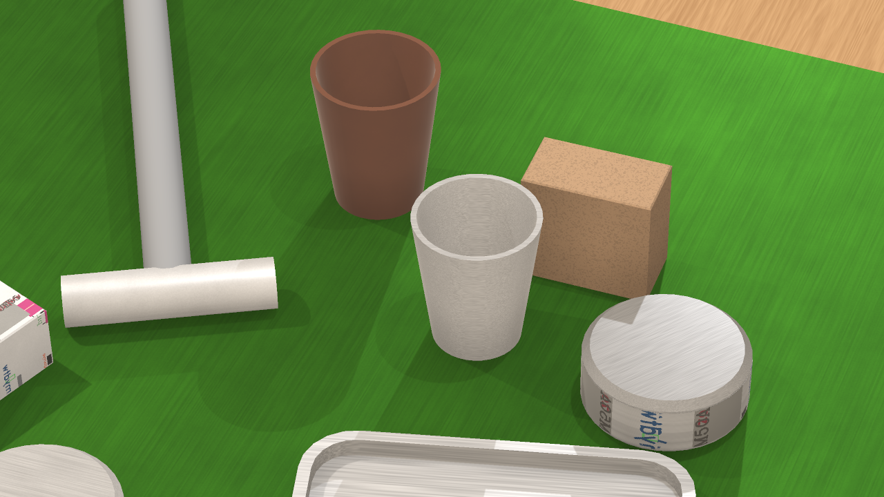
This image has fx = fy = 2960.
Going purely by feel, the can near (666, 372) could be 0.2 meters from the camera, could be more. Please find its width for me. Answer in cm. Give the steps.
Distance from the camera ≈ 146.0 cm
Endpoints: (580, 368), (751, 376)
Apparent span = √((751 - 580)² + (376 - 368)²) = 171 px
Actual span = distance from the camera × apparent span / focal length = 146.0 × 171 / 2960 = 8.4 cm
